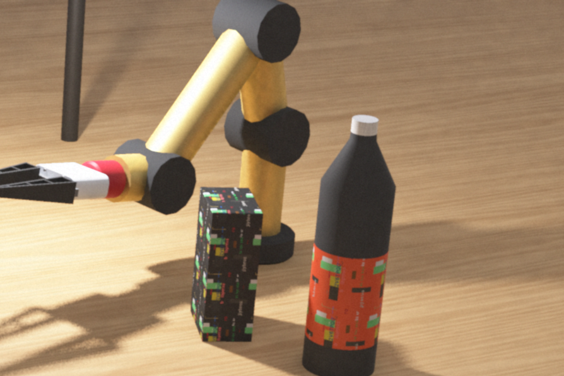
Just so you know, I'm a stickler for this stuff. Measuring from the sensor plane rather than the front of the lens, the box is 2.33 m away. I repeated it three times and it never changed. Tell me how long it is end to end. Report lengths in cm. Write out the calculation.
Depth ≈ 233.0 cm (given)
Edges: (220, 341), (232, 187)
Span in the image = √((232 − 220)² + (341 − 187)²) = 154 px
Focal length ≈ 1890 px
True span = depth × span in the image / focal length = 233.0 × 154 / 1890 = 19.0 cm
